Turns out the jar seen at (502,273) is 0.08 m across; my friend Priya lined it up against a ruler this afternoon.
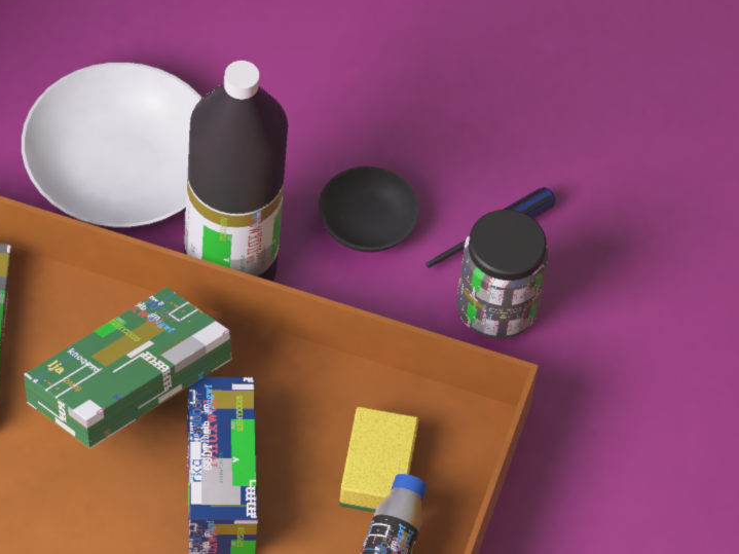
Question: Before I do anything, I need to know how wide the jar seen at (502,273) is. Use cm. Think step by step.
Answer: Actual size ~ 8.0 cm (your figure)
So the width is 8.0 cm.
